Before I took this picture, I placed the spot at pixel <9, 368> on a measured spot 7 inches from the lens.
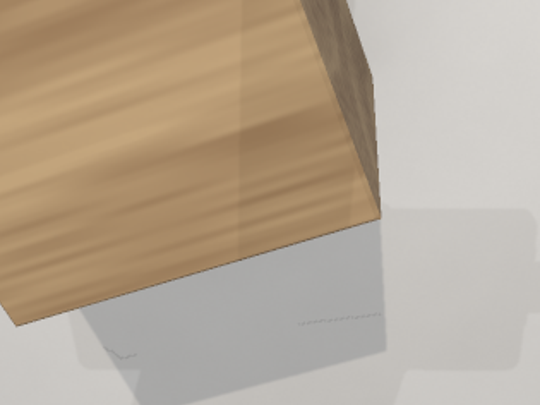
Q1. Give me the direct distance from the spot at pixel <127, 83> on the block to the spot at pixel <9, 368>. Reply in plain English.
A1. The distance from the spot at pixel <127, 83> on the block to the spot at pixel <9, 368> is 4 inches.

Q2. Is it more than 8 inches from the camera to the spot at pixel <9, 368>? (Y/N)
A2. N

